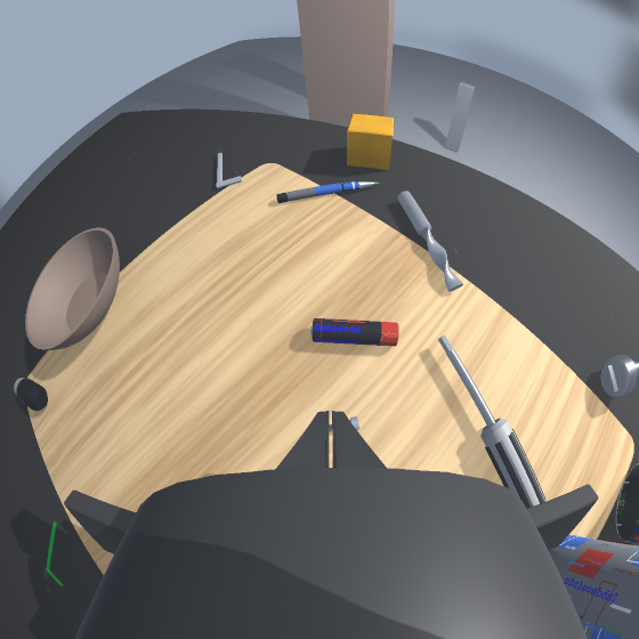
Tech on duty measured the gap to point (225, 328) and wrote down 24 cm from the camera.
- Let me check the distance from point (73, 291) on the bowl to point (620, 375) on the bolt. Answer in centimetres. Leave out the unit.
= 59
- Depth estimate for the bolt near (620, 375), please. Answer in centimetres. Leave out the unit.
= 16.2
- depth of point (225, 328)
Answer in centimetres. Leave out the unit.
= 24
